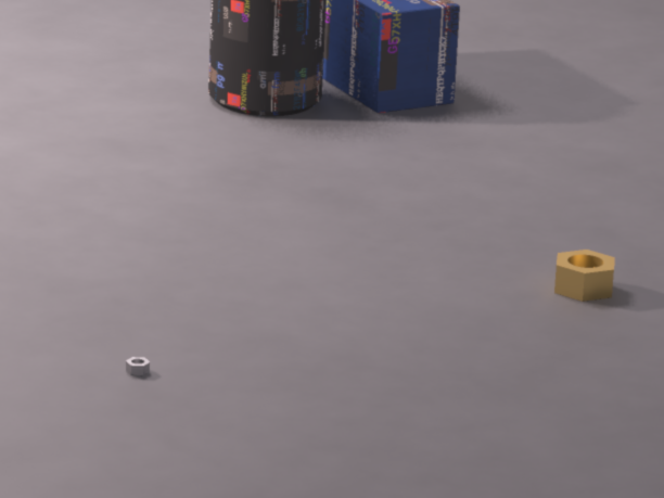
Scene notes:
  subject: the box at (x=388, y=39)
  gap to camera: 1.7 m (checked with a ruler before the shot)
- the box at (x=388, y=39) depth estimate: 1.7 m
